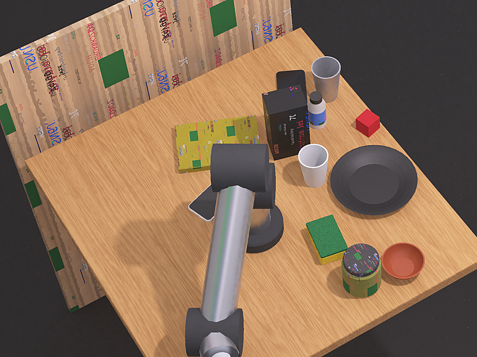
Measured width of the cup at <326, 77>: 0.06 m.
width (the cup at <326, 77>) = 0.06 m
